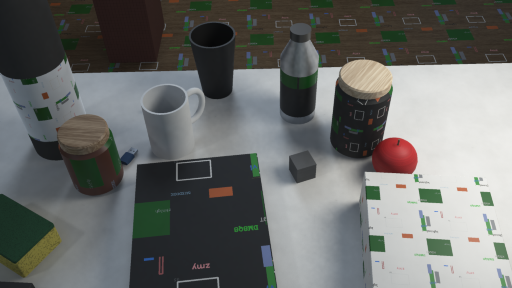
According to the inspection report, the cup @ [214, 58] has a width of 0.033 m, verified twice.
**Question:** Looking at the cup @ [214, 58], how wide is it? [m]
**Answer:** The stated value is 0.033 m.

